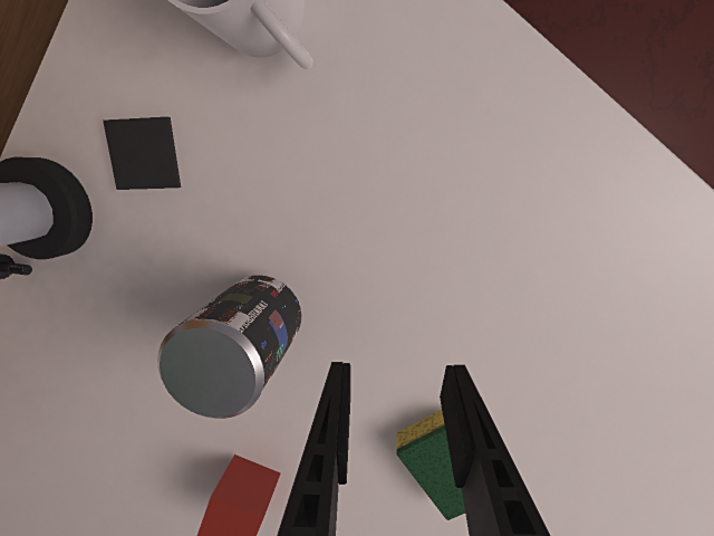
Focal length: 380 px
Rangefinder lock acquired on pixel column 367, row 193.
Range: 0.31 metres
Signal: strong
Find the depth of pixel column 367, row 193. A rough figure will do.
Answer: 0.31 metres
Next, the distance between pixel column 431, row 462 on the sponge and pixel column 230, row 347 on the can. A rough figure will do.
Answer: 0.22 metres
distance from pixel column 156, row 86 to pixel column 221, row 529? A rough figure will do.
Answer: 0.4 metres
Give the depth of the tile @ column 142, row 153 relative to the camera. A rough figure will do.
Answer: 0.32 metres
